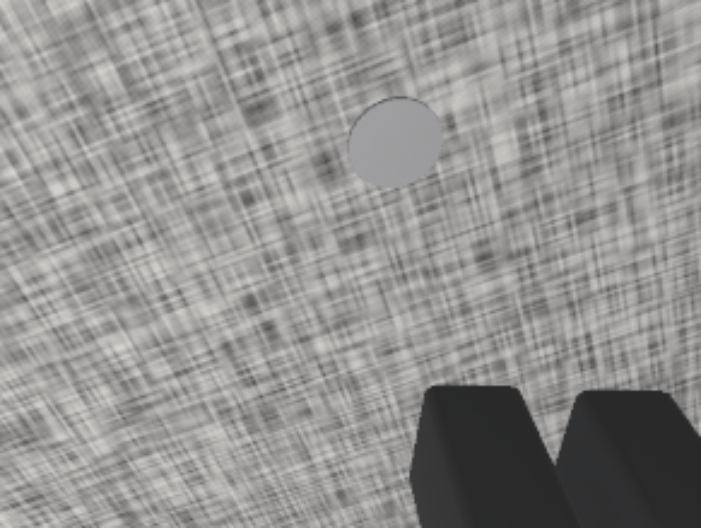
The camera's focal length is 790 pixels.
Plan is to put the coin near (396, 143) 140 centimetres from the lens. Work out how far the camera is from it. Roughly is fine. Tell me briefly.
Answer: Roughly 21 centimetres.
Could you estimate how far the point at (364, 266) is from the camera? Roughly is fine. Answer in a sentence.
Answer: It's 24 centimetres away.
